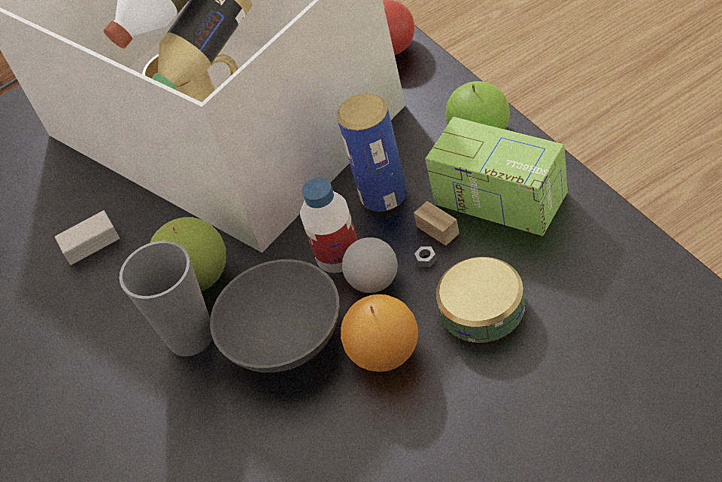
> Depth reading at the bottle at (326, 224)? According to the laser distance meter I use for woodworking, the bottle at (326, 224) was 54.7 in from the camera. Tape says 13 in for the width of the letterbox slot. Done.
54.7 in
